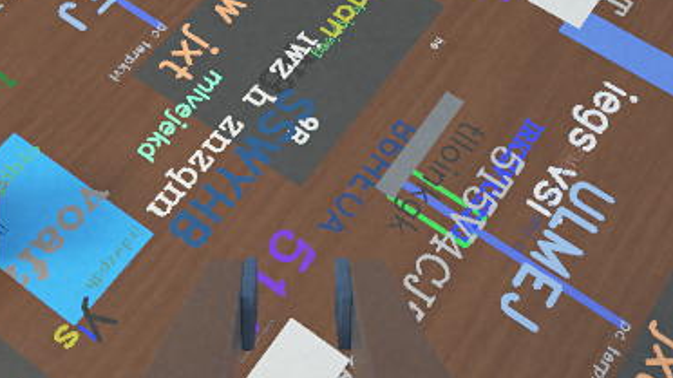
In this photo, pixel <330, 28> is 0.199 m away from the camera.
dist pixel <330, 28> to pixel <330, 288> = 0.07 m
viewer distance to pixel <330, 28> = 0.199 m
